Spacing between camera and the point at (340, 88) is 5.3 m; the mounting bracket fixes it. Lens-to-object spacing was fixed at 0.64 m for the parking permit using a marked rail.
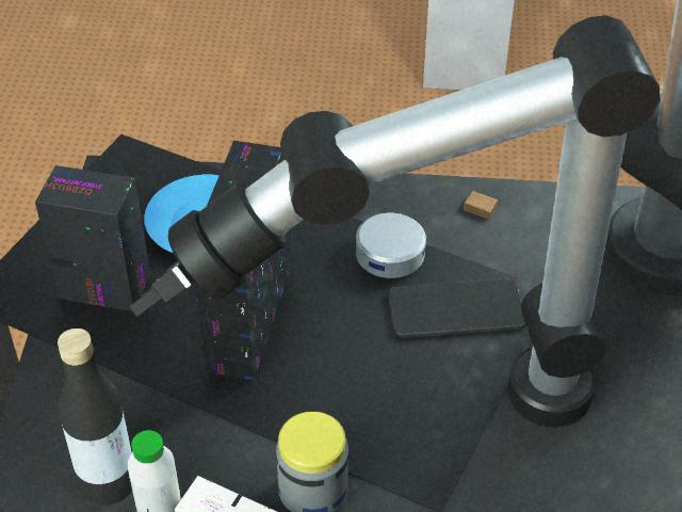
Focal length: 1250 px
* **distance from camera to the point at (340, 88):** 5.3 m
